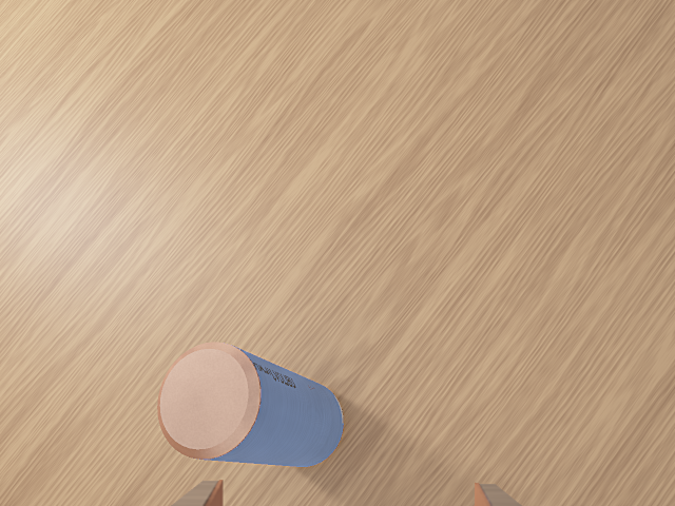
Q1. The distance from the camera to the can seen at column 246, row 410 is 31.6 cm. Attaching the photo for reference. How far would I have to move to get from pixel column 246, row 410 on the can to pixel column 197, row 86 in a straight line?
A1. 39.5 cm.

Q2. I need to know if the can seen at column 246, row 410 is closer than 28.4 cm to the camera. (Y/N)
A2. N.

